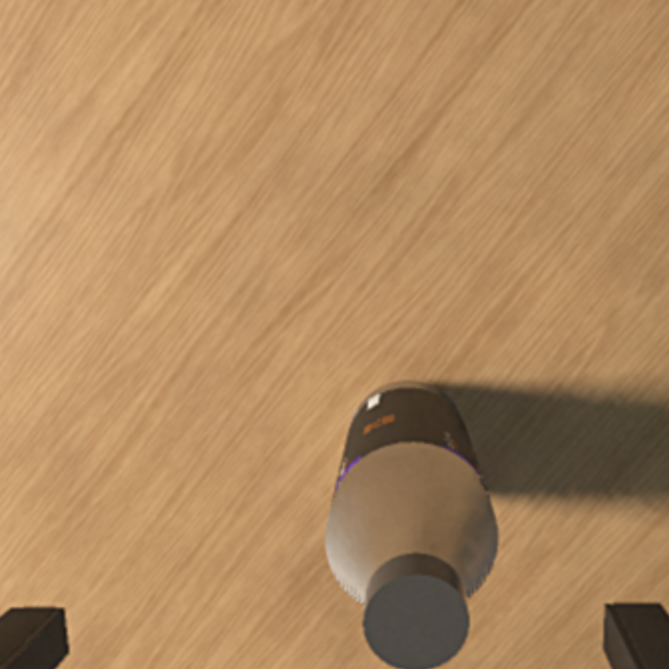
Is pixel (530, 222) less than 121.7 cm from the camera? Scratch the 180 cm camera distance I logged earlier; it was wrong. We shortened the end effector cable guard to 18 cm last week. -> Yes
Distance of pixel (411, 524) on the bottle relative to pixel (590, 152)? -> 21.1 cm
